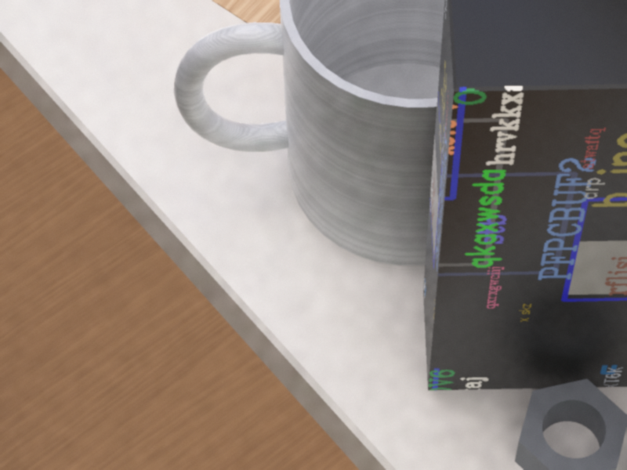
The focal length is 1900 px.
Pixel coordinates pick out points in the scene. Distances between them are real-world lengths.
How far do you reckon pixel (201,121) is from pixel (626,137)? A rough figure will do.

Somewhere around 18 cm.

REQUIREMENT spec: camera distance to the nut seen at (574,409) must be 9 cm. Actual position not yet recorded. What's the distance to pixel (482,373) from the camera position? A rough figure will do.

Roughly 62 cm from the viewpoint.

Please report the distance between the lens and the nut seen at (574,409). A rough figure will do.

I'd say 62 cm.

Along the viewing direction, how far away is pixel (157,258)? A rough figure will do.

Somewhere near 157 cm.

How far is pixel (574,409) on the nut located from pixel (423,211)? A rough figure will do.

Approximately 8 cm.

